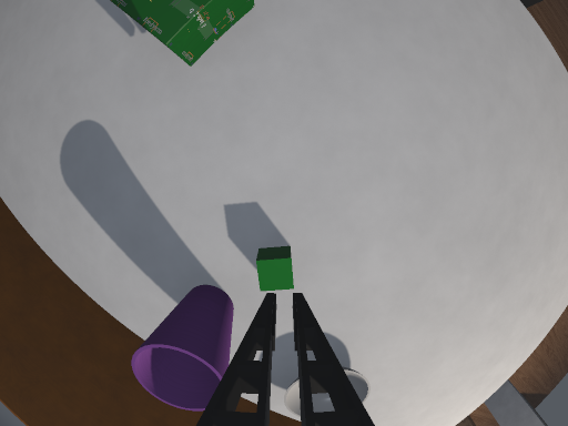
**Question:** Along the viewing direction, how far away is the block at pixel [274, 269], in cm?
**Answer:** About 23.4 cm.

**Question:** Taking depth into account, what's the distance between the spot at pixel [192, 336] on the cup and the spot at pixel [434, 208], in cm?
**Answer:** Roughly 25.9 cm.

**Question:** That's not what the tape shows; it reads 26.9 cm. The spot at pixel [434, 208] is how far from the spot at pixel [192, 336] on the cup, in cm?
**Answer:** I get 26.9 cm.

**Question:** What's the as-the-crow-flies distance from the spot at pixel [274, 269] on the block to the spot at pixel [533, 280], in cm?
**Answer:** 42.1 cm

